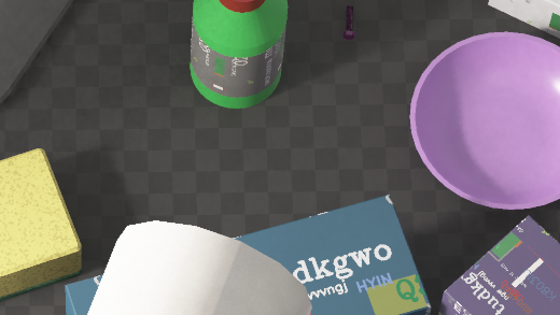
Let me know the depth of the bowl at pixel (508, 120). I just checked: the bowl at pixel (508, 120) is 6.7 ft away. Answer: 6.7 ft
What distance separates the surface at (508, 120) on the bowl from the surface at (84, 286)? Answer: roughly 0.9 ft
